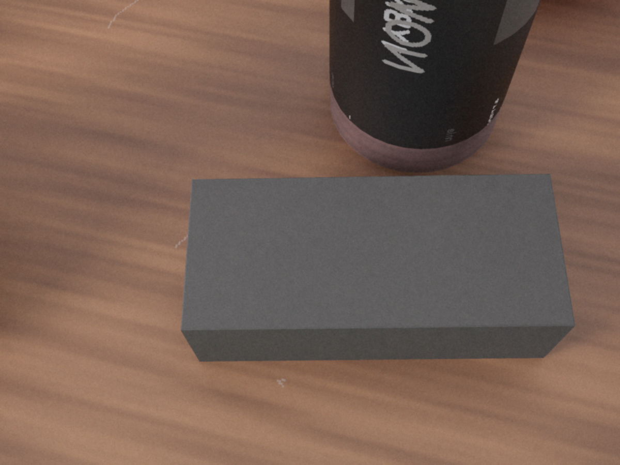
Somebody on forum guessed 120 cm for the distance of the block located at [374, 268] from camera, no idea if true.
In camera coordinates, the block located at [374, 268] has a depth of 19.4 cm.
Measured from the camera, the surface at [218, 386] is 21.3 cm away.
